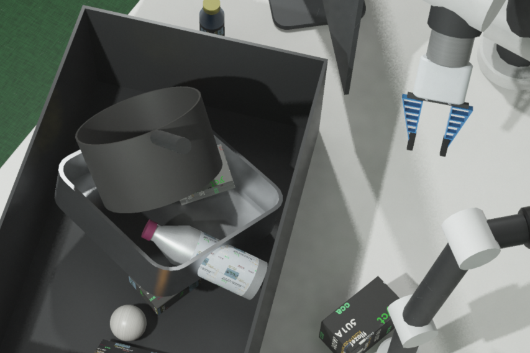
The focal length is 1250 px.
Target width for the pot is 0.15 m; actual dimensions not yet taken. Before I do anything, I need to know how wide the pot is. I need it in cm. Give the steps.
Distance: about 185.8 cm
Endpoints: (89, 171), (212, 130)
Size in pixels = sqrt((212 - 89)^2 + (171 - 130)^2) = 130 px
Physical size = distance * size in pixels / focal length = 185.8 * 130 / 1250 = 19.3 cm
